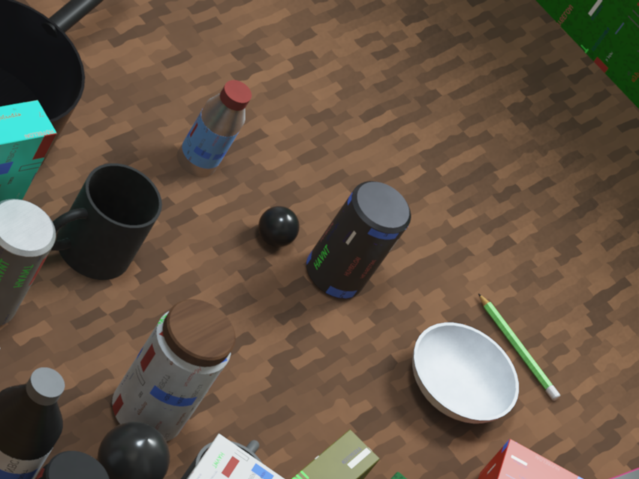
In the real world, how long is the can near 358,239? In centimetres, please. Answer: The longest visible dimension of the can near 358,239 is 13 centimetres.
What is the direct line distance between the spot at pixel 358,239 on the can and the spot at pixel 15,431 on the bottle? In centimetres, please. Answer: A straight line from the spot at pixel 358,239 on the can to the spot at pixel 15,431 on the bottle would be 50 centimetres long.
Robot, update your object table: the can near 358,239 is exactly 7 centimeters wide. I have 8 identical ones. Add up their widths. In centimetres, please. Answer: That would be 56 centimetres.
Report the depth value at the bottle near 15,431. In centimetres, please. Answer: Along the camera's viewing axis, the bottle near 15,431 is 214 centimetres out.
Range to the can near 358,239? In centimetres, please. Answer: The depth of the can near 358,239 is 253 centimetres.
